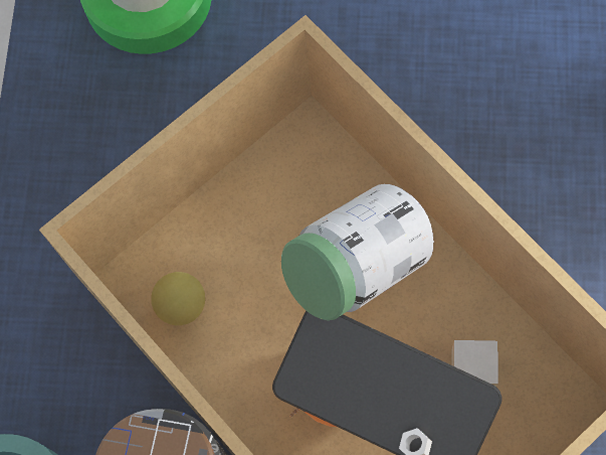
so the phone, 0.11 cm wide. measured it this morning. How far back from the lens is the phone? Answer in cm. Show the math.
0.11 cm can't be right, so I'll go by the picture.
Actual span ~ 7.5 cm
Edge pixels: (365, 439), (408, 345)
Apparent span = sqrt((408 - 365)**2 + (439 - 345)**2) = 103 px
Focal length ~ 1190 px
Distance = focal length * actual span / apparent span = 1190 * 7.5 / 103 = 86.7 cm
